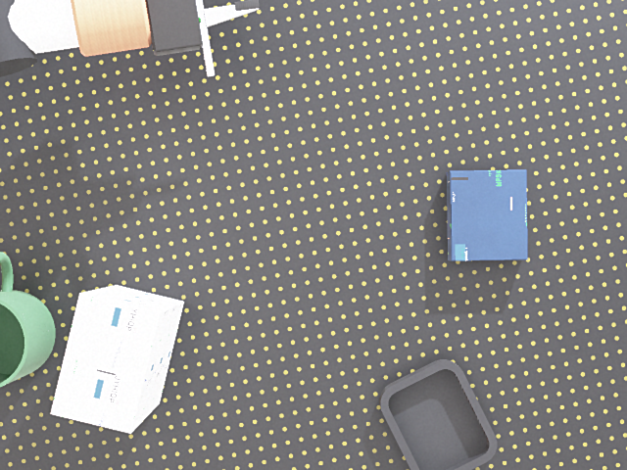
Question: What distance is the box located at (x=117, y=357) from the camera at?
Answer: Around 962 mm.

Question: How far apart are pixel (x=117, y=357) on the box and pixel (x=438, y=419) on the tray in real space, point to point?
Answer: Around 333 mm.

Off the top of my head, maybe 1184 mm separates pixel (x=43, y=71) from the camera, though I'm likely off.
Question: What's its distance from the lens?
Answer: Around 1143 mm.

